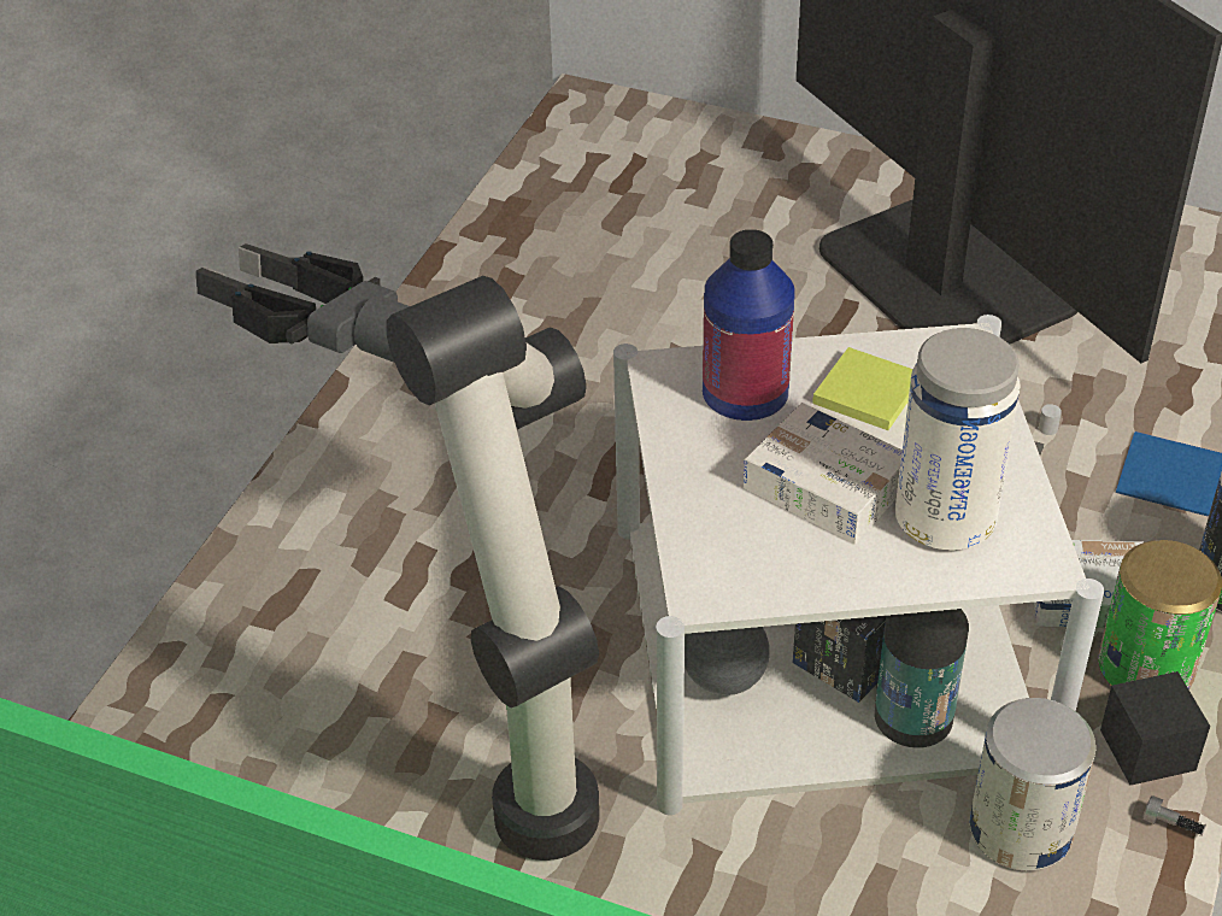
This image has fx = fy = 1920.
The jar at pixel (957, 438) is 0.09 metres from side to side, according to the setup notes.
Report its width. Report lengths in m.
0.09 metres

